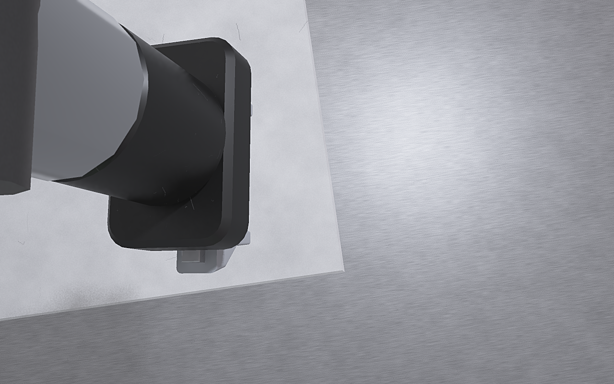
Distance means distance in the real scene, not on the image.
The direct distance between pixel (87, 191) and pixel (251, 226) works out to 15.2cm.
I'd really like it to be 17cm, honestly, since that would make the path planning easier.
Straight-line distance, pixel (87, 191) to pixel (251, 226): 15.2cm.
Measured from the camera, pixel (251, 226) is 54.3cm away.
